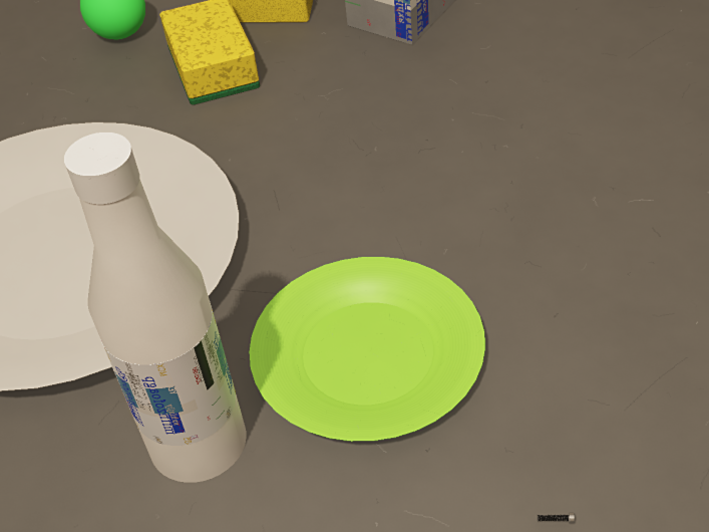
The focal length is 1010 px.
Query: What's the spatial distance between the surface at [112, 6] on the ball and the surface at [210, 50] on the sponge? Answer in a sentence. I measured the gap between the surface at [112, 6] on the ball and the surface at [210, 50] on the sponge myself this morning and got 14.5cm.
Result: It comes to 14.5cm.
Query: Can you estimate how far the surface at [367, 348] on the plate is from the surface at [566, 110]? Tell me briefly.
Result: Straight line: 37.8cm.
